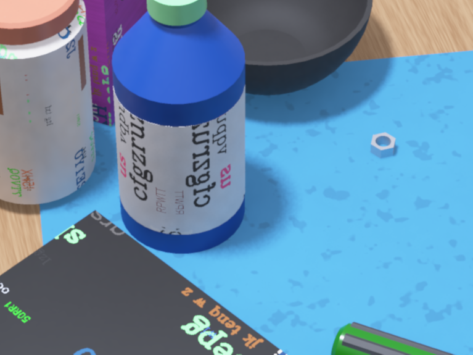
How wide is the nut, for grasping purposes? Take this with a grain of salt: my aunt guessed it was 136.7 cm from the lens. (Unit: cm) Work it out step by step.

Depth ≈ 116.1 cm
Edges: (371, 142), (394, 147)
Span in the image = √((394 − 371)² + (147 − 142)²) = 24 px
Focal length ≈ 2070 px
Actual span = depth × span in the image / focal length = 116.1 × 24 / 2070 = 1.3 cm
